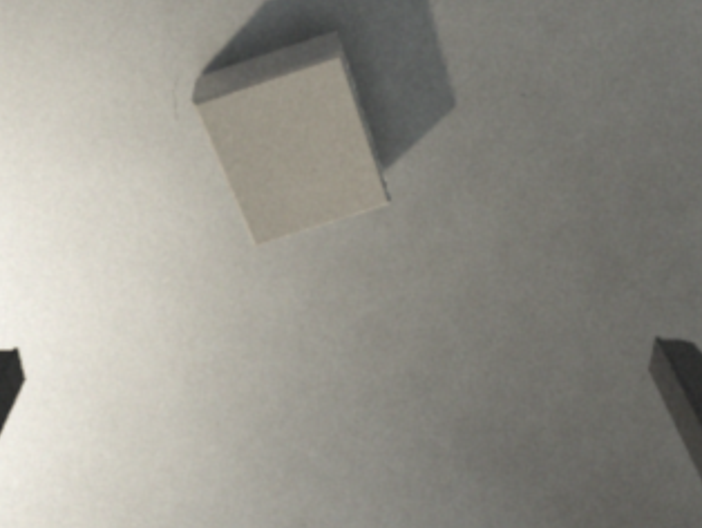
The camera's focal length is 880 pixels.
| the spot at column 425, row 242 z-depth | 11.1 in. |
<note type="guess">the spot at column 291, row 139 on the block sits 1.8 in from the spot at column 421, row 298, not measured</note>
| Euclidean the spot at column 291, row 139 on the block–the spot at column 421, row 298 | 3.2 in. |
